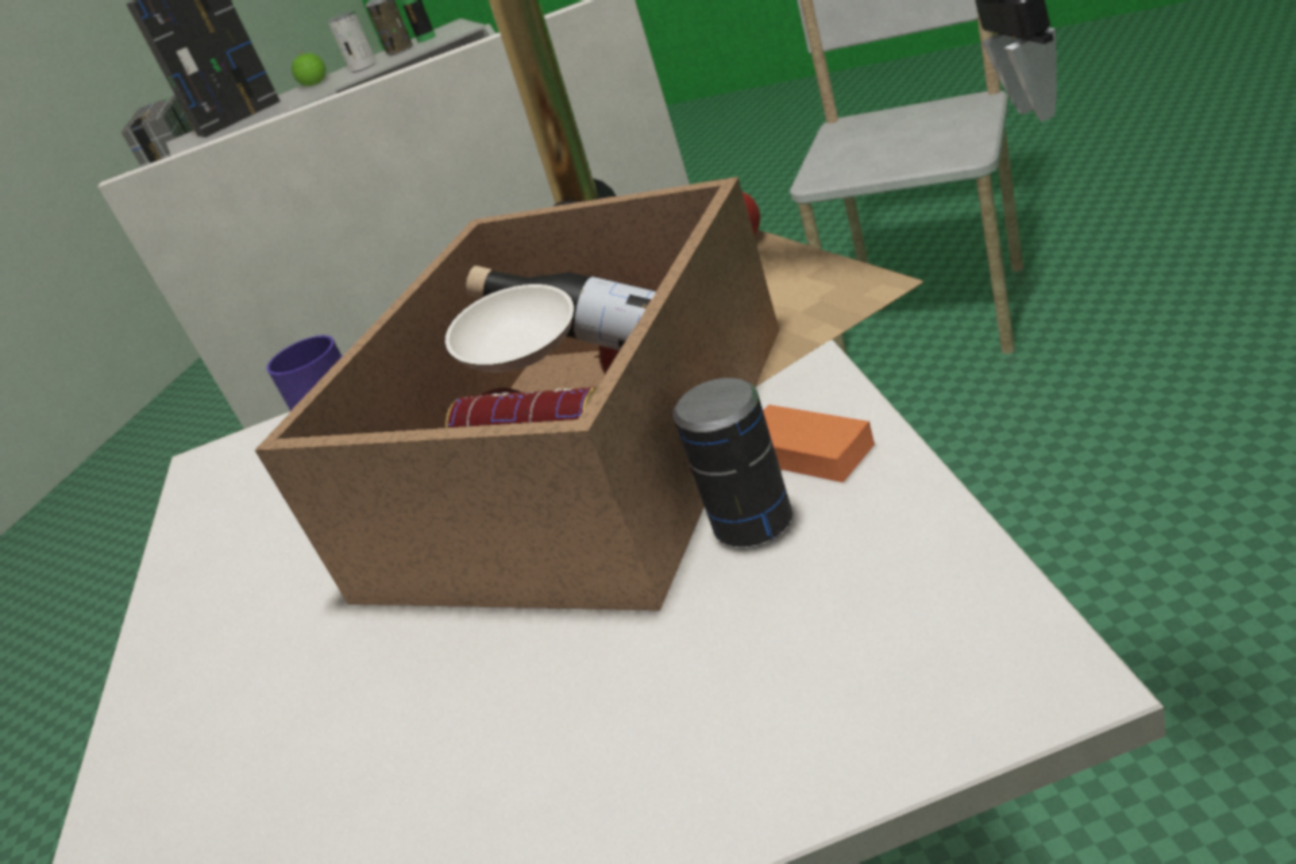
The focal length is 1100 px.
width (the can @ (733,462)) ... 6.3 centimetres
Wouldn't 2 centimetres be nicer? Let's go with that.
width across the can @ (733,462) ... 6.3 centimetres
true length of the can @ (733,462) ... 13.2 centimetres
